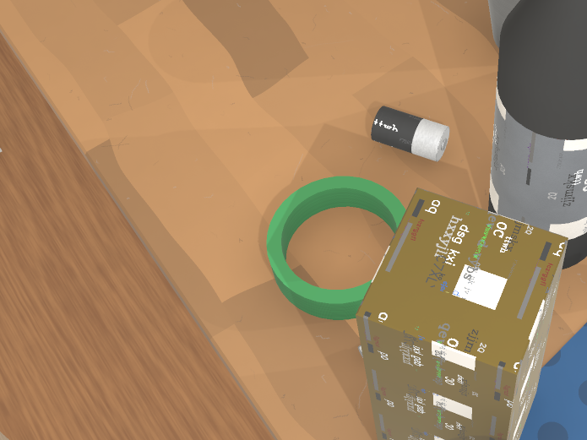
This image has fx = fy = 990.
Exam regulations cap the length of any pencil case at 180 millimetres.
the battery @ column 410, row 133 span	54 millimetres
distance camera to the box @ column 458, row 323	425 millimetres
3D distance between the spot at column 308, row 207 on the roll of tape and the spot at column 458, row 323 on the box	266 millimetres
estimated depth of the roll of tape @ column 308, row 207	672 millimetres
